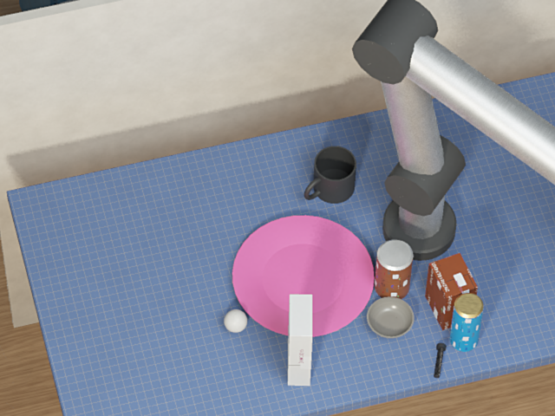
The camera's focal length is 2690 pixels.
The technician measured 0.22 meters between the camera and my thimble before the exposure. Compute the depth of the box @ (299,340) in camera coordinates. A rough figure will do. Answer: Roughly 4.8 meters
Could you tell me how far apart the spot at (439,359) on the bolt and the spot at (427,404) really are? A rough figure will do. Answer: Roughly 0.8 meters
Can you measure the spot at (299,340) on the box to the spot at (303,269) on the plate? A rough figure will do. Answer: Roughly 0.3 meters
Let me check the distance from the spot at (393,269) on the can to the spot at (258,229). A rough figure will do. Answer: Roughly 0.3 meters
